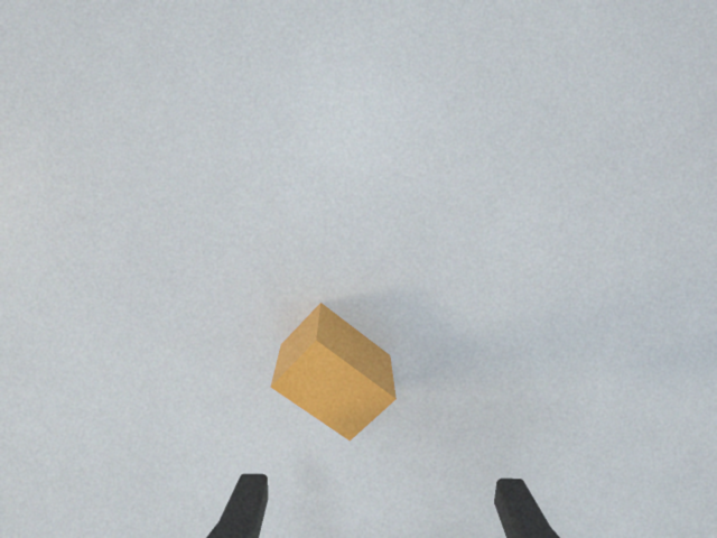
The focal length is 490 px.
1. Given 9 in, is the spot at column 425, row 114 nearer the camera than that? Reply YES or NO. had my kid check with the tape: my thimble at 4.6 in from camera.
YES
